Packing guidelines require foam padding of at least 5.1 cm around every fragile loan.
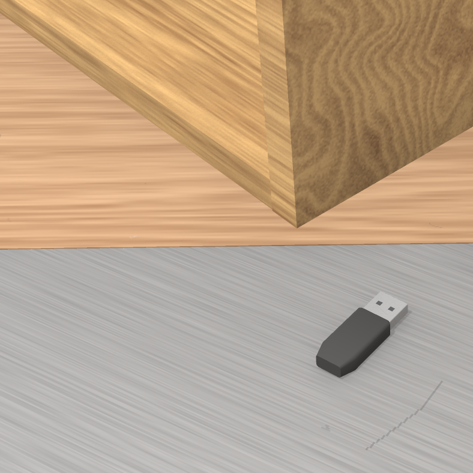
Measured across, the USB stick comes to 1.5 cm.
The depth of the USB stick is 44.9 cm.
